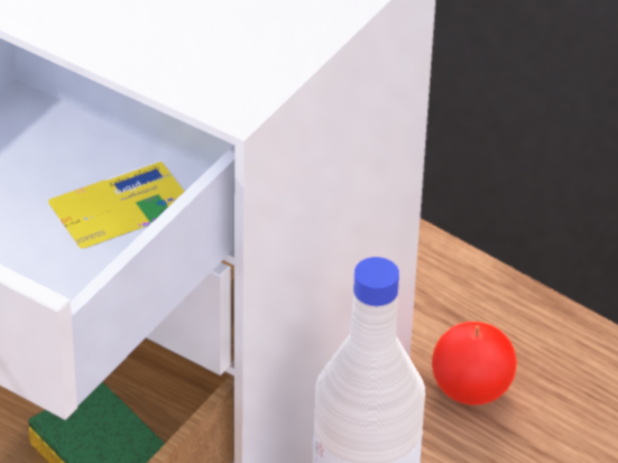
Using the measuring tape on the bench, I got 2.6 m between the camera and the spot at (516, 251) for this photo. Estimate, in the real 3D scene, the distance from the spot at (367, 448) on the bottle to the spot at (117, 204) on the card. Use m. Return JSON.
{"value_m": 0.26}
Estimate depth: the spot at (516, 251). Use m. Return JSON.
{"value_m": 2.6}
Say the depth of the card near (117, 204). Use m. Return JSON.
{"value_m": 1.74}
